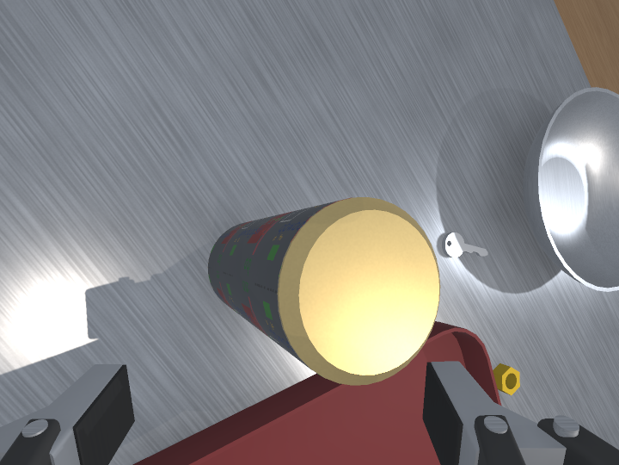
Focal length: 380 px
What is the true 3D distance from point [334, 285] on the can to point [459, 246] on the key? 216 millimetres.
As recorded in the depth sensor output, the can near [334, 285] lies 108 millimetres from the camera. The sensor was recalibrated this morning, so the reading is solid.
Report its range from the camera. 108 millimetres.
